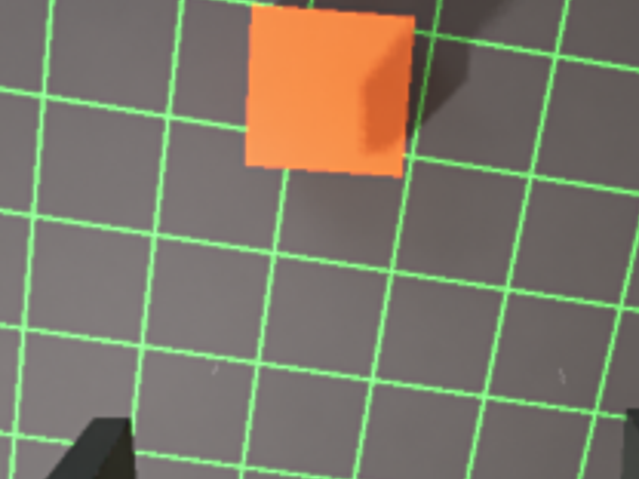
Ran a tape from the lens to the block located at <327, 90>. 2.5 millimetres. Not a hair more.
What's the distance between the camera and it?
Roughly 153 millimetres. The 2.5 millimetres figure must have the wrong number or unit.
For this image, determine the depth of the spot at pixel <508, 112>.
Roughly 183 millimetres.
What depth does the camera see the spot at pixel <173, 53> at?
185 millimetres from the camera.
